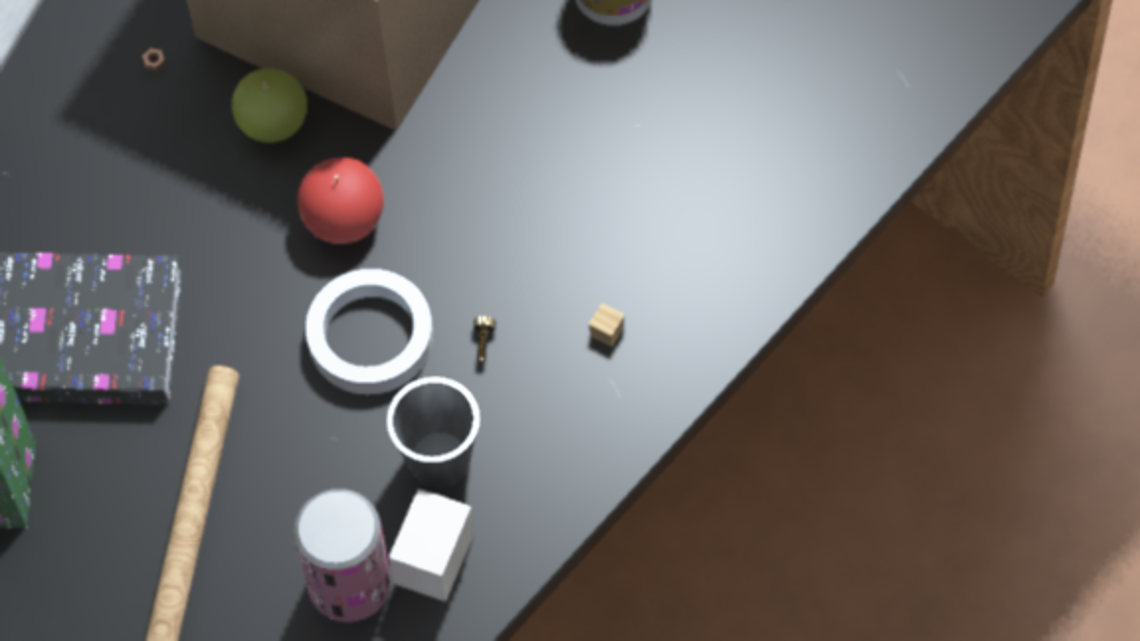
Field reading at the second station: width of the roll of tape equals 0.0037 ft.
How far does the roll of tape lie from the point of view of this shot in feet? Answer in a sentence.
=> I'd estimate 9.7 ft.
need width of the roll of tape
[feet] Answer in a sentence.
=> 0.0037 ft can't be right. It looks like about 0.3 ft.
